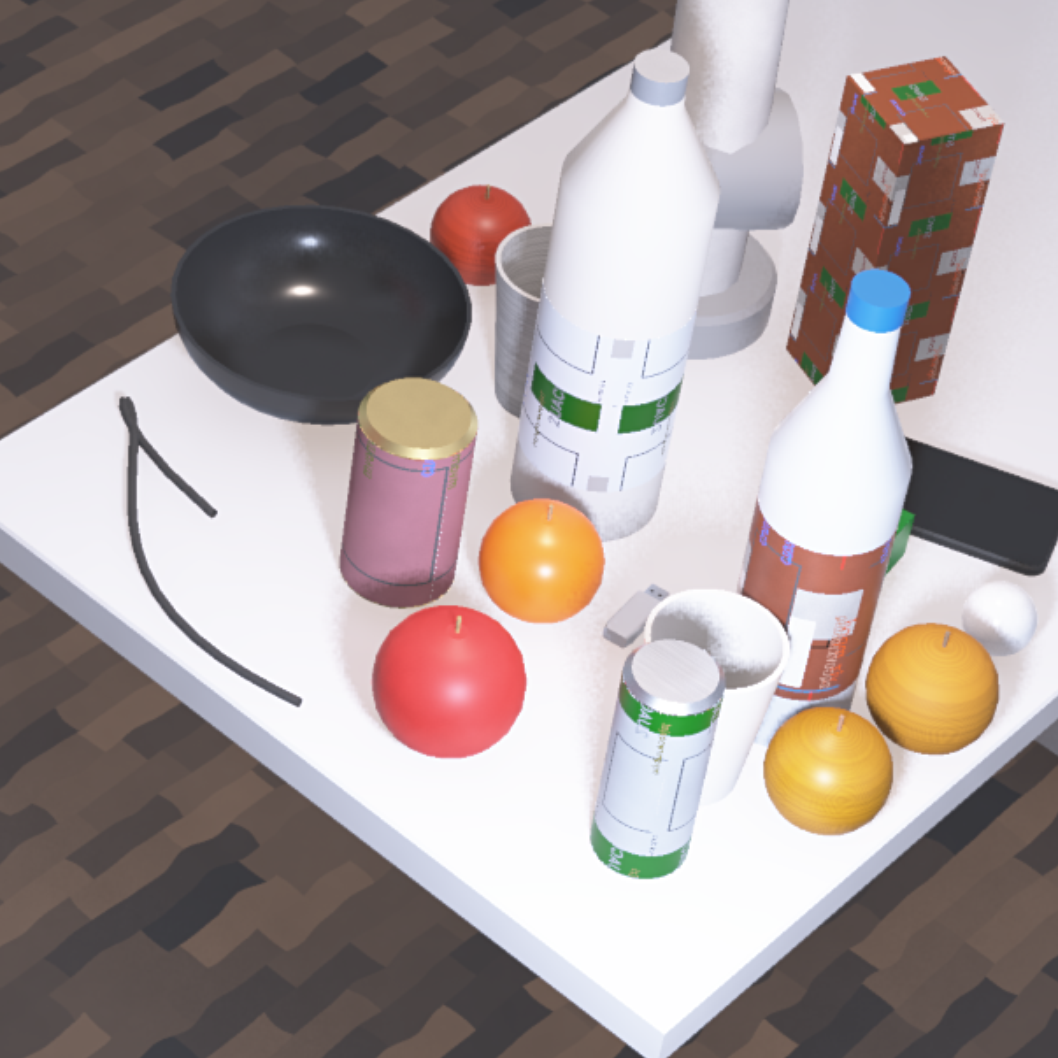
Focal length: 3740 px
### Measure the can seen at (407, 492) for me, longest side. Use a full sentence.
The longest visible dimension of the can seen at (407, 492) is 0.13m.

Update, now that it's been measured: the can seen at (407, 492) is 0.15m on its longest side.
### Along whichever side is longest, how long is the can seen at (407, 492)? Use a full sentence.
The overall length of the can seen at (407, 492) works out to 0.15m.

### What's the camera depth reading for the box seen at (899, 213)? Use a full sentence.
Seen from the camera, the box seen at (899, 213) lies at a depth of 2.46m.

